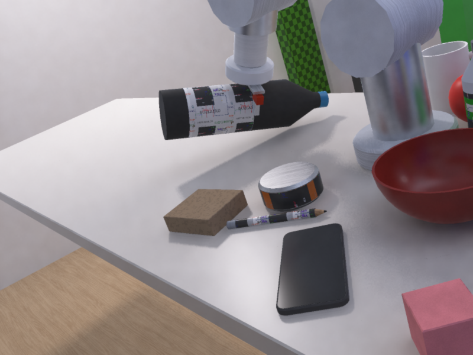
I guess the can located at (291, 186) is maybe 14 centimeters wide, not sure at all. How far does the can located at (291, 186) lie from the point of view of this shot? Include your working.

Actual span ≈ 8.2 cm
Endpoints: (261, 195), (321, 177)
Span in pixels = √((321 − 261)² + (195 − 177)²) = 63 px
Focal length ≈ 510 px
Depth = focal length × actual span / span in pixels = 510 × 8.2 / 63 = 66.4 cm
